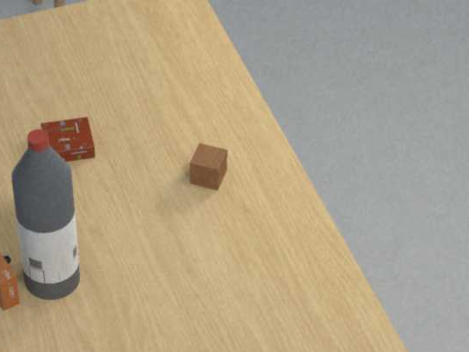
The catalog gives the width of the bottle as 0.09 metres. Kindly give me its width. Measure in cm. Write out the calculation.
Physical size = 9.0 cm (your figure)
There's nothing to calculate: the width is 9.0 cm.
